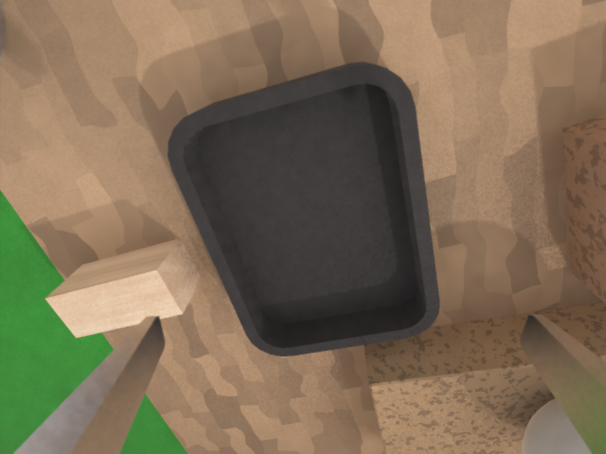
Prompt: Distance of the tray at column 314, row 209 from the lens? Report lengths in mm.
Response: About 152 mm from the camera.

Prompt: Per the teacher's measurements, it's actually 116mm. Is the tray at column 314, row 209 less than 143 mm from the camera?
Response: yep

